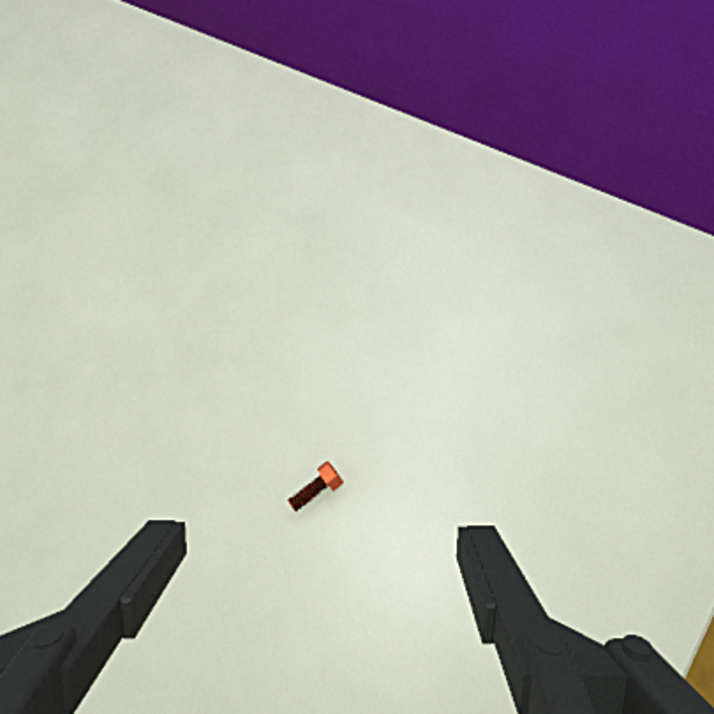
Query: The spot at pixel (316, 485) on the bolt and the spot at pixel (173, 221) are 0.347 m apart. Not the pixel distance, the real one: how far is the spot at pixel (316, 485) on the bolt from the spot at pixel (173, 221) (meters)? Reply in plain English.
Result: A straight line from the spot at pixel (316, 485) on the bolt to the spot at pixel (173, 221) would be 0.347 m long.
